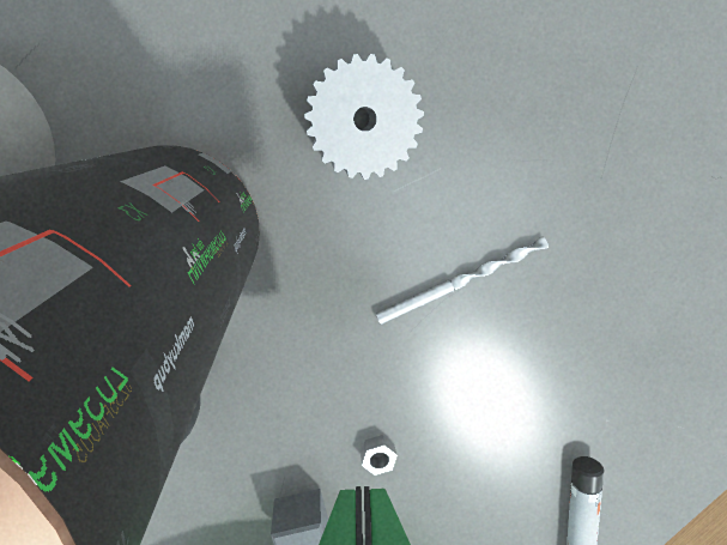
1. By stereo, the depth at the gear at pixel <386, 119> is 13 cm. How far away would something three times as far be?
39 cm
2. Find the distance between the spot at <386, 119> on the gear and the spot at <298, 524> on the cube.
15 cm
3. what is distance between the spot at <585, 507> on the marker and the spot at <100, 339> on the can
21.3 cm
